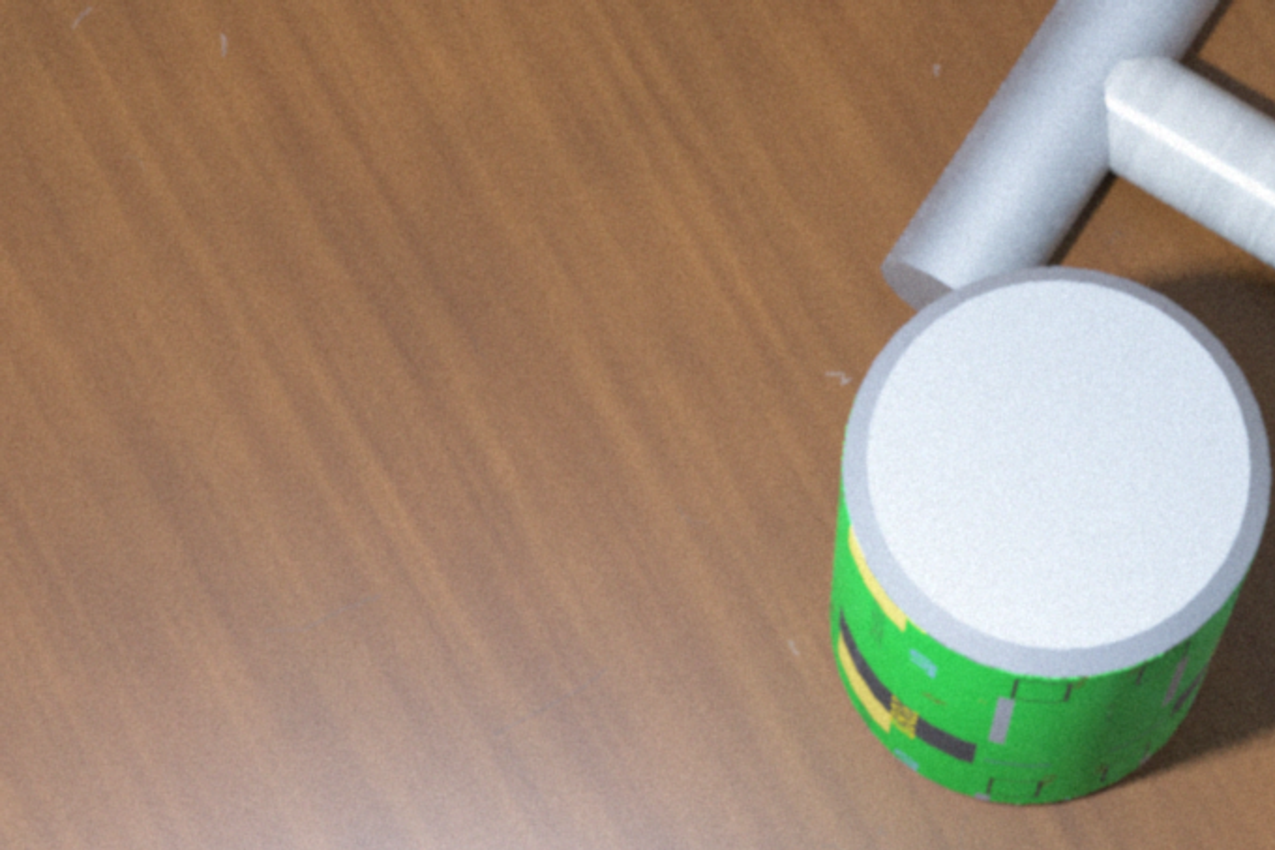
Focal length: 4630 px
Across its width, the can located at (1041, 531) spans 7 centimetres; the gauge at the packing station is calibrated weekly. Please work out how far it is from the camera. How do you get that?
True size = 7.0 cm (given)
Opposite edges: (838, 513), (1250, 559)
Size in the image = sqrt((1250 - 838)^2 + (559 - 513)^2) = 415 px
Depth = focal length * true size / size in the image = 4630 * 7.0 / 415 = 78.1 cm
